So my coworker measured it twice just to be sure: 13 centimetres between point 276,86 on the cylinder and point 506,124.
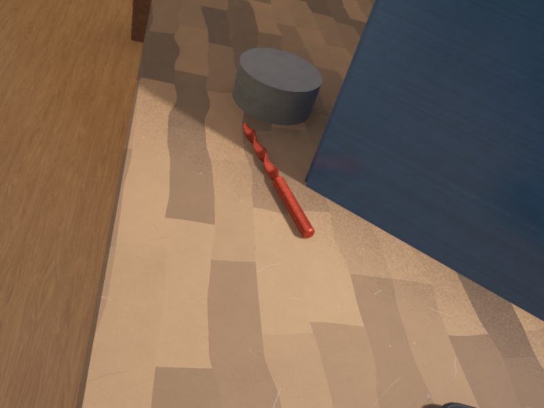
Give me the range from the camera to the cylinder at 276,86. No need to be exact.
27 centimetres

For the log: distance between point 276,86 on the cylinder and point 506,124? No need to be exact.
13 centimetres

